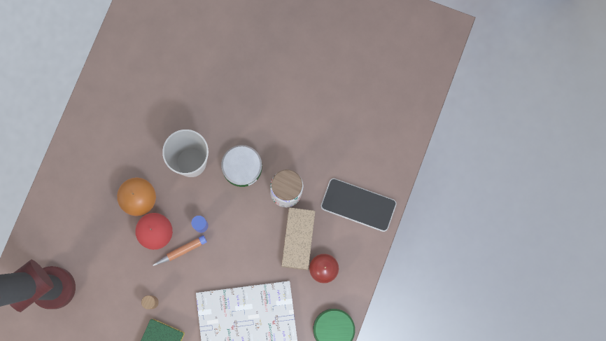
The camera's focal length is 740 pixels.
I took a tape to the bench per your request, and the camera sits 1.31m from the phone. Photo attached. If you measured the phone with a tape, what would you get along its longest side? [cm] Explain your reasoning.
Depth = 131.0 cm (from the question)
Edges: (325, 193), (391, 216)
Size in the image = sqrt((391 - 325)^2 + (216 - 193)^2) = 70 px
Physical size = depth * size in the image / focal length = 131.0 * 70 / 740 = 12.4 cm
